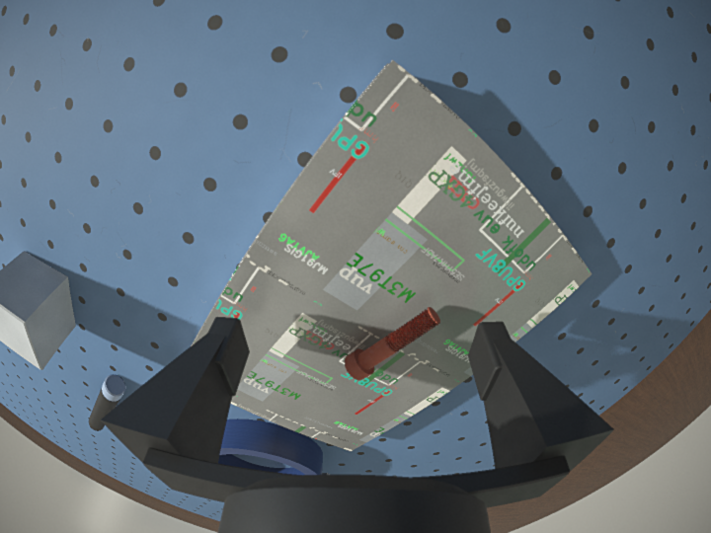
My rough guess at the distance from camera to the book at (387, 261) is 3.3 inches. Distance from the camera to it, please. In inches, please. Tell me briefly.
Around 4.5 inches.
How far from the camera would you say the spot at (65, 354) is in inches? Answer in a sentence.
The camera is 6.9 inches from the spot at (65, 354).
